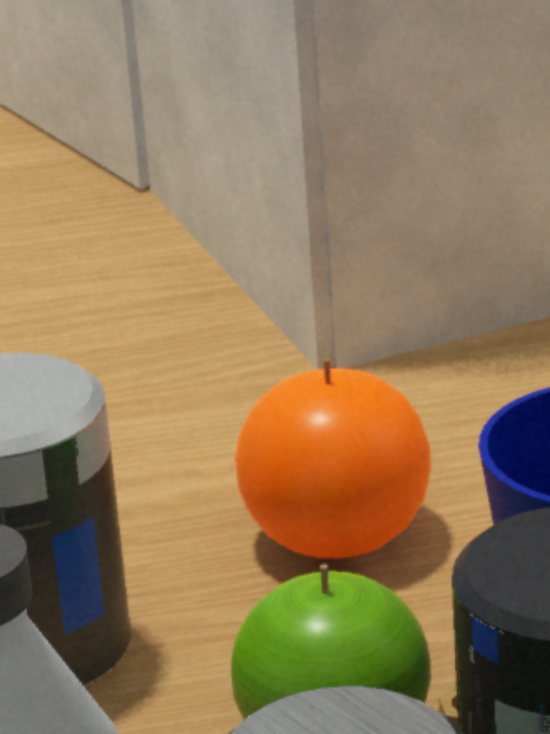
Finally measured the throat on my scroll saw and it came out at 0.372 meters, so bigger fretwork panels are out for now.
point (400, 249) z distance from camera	1.099 meters.
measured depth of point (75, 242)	1.256 meters.
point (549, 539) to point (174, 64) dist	0.515 meters.
